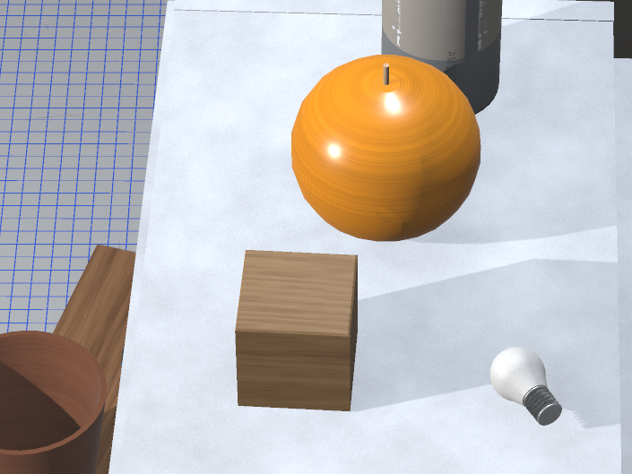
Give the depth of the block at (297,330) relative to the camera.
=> Roughly 1.35 metres
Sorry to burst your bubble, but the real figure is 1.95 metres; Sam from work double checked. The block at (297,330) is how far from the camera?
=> 1.95 metres
